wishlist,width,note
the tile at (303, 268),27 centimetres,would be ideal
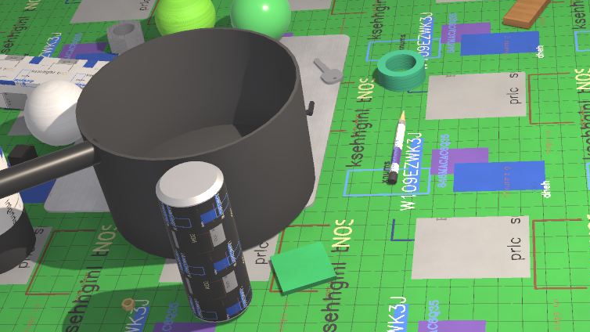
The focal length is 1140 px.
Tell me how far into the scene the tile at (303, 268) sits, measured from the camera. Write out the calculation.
Actual size ≈ 4.7 cm
Edge pixels: (276, 276), (328, 260)
Apparent size = √((328 - 276)² + (276 - 260)²) = 54 px
Distance = focal length × actual size / apparent size = 1140 × 4.7 / 54 = 99.2 cm
